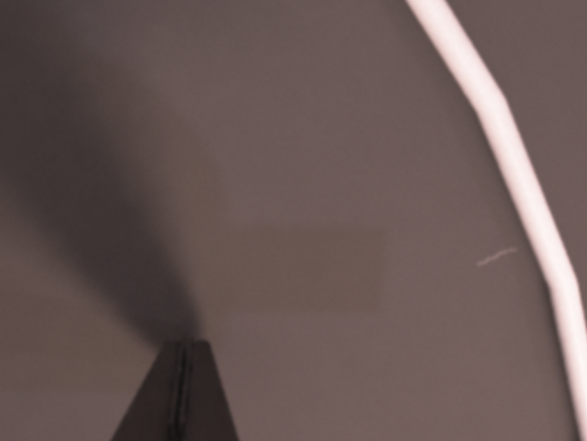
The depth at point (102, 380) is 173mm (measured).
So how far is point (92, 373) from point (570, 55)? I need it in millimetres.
152mm
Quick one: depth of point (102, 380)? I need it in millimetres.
173mm
